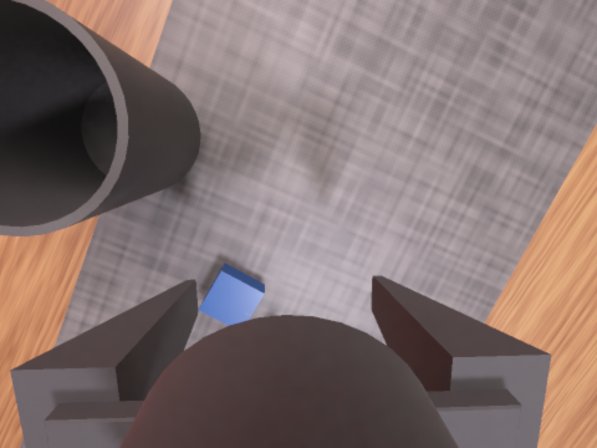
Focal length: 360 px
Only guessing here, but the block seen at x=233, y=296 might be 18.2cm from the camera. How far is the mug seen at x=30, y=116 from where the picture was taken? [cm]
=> 15.6 centimeters
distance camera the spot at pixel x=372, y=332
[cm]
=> 24.3 centimeters
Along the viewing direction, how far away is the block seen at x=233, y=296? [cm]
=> 21.4 centimeters
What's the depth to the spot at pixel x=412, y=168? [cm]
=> 22.2 centimeters
